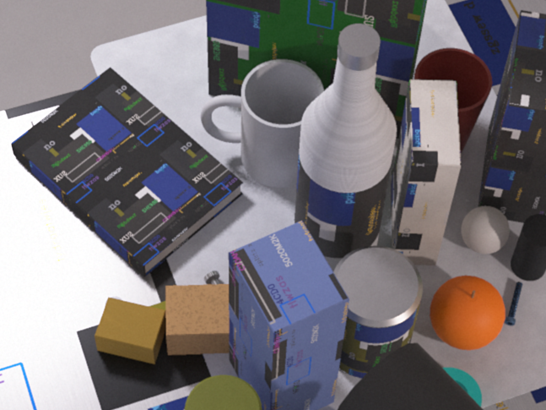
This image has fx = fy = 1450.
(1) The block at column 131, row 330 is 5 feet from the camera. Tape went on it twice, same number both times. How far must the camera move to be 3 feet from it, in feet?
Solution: 2
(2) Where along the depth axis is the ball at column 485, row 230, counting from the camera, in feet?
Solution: 5
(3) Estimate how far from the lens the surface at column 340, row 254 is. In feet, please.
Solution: 5
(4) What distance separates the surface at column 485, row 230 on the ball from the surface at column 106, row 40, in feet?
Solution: 4
